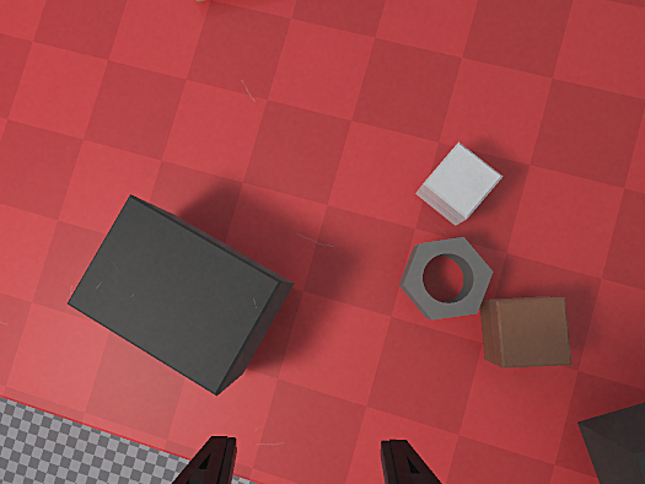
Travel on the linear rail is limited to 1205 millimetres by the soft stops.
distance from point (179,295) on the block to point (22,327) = 129 millimetres.
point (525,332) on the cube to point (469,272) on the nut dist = 39 millimetres.
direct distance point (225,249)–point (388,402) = 123 millimetres.
